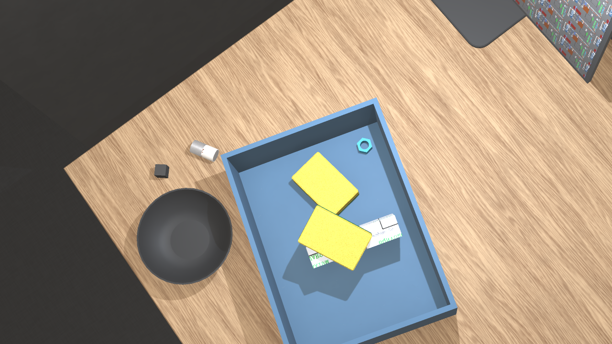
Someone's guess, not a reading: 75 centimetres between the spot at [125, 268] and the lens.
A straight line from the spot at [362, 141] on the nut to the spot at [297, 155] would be 13 centimetres long.
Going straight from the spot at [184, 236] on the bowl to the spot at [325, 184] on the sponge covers 29 centimetres.
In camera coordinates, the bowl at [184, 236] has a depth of 192 centimetres.
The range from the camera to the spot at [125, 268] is 290 centimetres.
